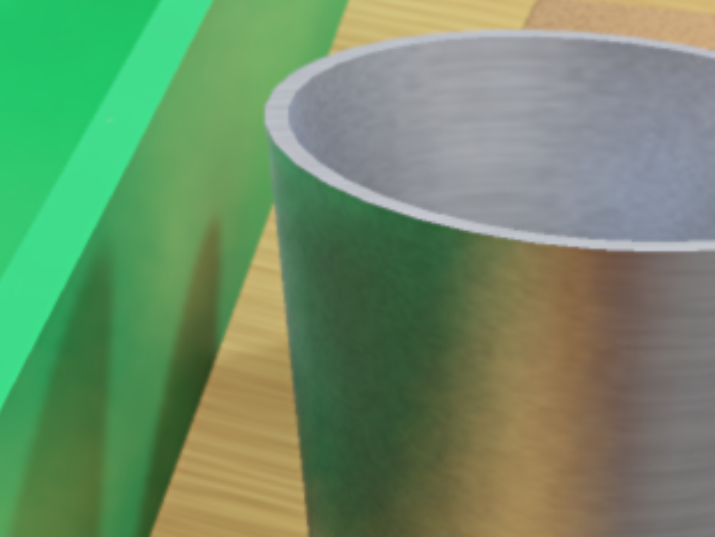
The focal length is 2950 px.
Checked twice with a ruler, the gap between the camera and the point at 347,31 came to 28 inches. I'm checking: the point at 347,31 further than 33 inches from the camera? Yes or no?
No

